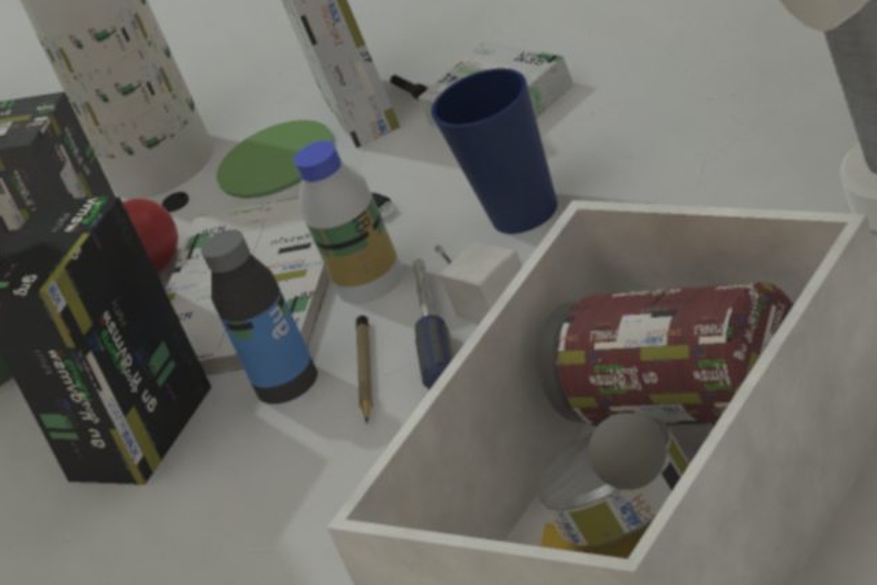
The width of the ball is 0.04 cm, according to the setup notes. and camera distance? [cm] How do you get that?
0.04 cm can't be right, so I'll go by the picture.
True span ≈ 4.1 cm
Opposite edges: (589, 451), (665, 451)
Span in pixels = 665 - 589 = 76 px
Focal length ≈ 2900 px
Distance from the camera = focal length · true span / span in pixels = 2900 · 4.1 / 76 = 156.4 cm
